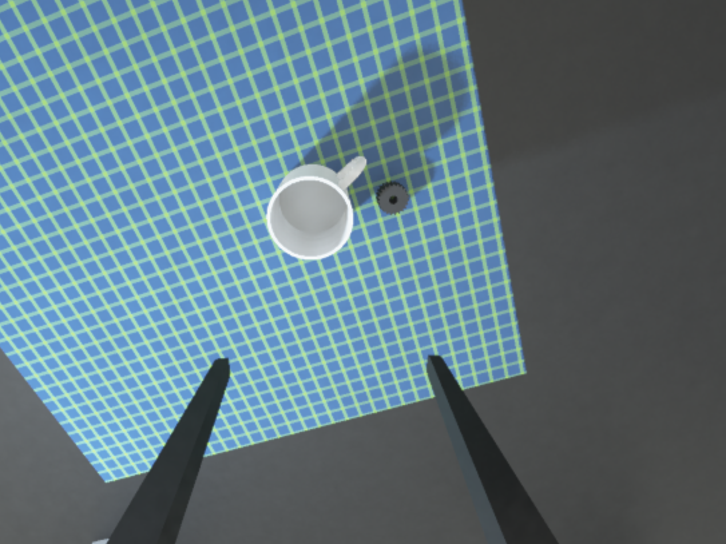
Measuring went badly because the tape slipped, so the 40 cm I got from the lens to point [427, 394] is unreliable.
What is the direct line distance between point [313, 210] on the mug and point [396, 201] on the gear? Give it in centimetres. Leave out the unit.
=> 10
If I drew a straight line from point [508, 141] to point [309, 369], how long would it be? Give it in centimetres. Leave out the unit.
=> 86.4
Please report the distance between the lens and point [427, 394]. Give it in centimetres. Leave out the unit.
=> 58.6
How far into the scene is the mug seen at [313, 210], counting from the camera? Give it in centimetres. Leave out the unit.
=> 44.6
